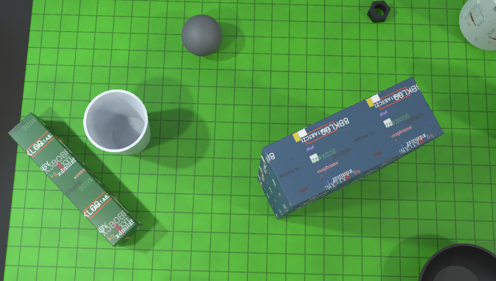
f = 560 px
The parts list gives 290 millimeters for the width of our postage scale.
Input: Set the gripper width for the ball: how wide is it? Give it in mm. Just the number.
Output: 51
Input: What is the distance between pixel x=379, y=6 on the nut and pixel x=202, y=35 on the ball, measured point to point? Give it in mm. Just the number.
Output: 249
